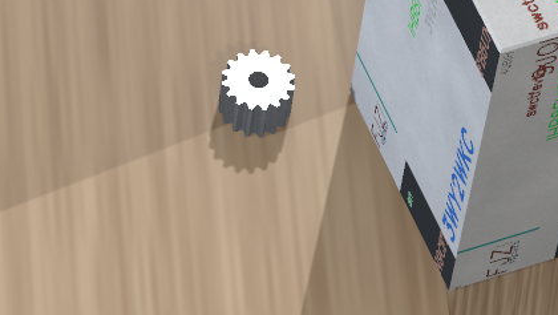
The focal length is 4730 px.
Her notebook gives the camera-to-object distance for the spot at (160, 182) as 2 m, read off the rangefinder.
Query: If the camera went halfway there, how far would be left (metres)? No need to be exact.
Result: 1 m
